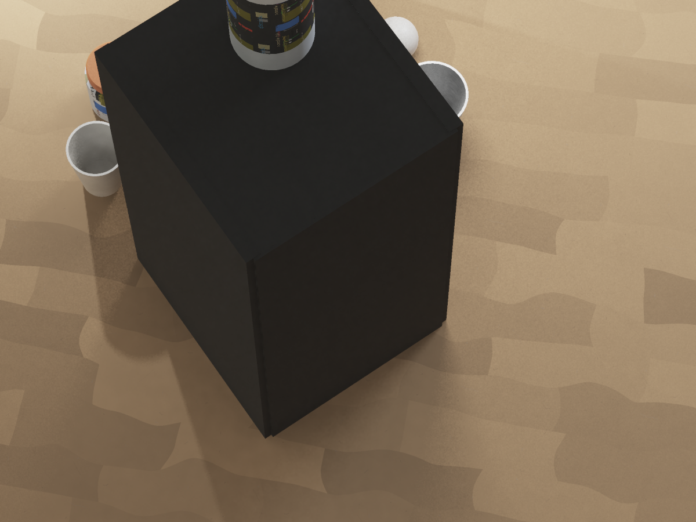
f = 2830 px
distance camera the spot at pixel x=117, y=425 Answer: It's about 3.4 m away.
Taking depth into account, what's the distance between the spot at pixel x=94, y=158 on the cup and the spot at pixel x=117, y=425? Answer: Roughly 0.34 m in a straight line.
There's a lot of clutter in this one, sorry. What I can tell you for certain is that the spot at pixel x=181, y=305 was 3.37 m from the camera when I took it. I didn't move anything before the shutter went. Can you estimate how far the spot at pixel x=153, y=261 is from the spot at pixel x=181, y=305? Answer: It comes to 0.06 m.
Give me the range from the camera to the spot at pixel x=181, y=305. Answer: Based on your figure, 3.37 m.
